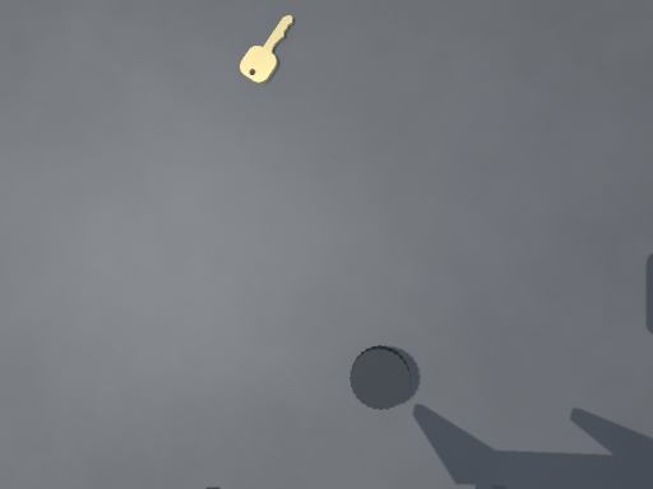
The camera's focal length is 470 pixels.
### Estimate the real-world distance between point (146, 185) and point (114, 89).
65 mm.

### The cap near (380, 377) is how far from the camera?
249 mm.

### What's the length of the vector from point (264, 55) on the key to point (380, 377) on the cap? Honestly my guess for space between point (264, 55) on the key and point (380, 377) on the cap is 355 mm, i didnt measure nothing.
195 mm.

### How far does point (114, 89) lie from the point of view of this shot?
295 mm.

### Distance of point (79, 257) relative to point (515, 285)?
257 mm.

